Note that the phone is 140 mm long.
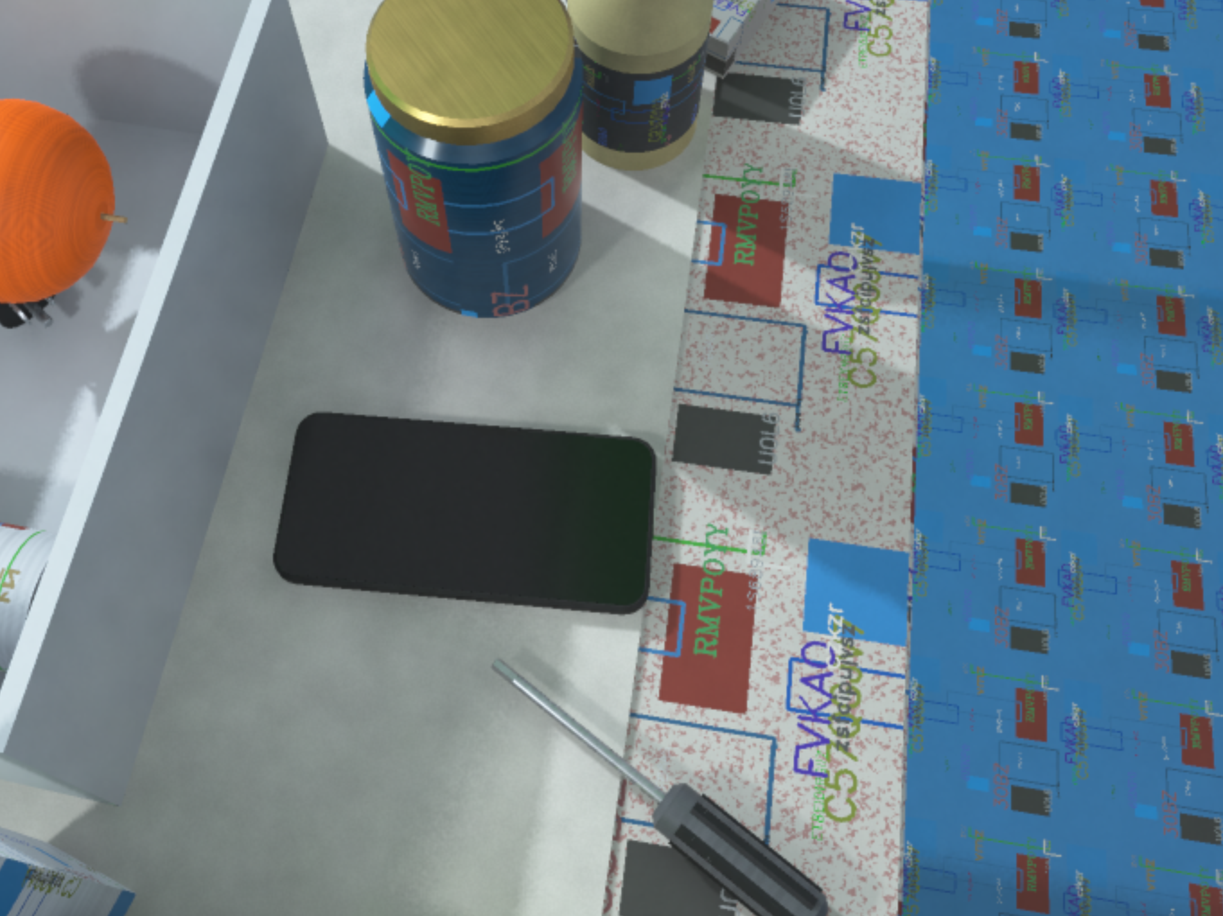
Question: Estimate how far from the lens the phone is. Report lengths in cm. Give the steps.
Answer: True size ≈ 14.0 cm (from the question)
Opposite edges: (284, 494), (652, 528)
Size in the image = √((652 - 284)² + (528 - 494)²) = 370 px
Focal length ≈ 1380 px
Depth = focal length · true size / size in the image = 1380 · 14.0 / 370 = 52.2 cm
